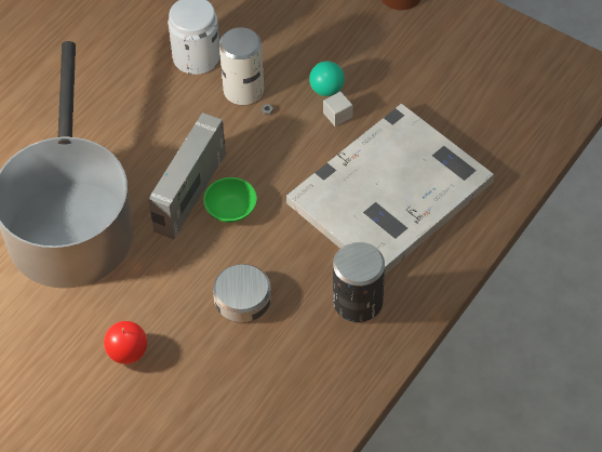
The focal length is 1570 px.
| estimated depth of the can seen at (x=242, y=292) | 2.29 meters |
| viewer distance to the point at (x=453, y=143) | 2.45 meters |
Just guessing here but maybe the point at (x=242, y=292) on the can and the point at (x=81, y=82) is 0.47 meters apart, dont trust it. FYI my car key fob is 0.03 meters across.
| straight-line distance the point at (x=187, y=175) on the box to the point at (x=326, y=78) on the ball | 0.3 meters |
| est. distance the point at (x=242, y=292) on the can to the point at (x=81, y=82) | 0.51 meters |
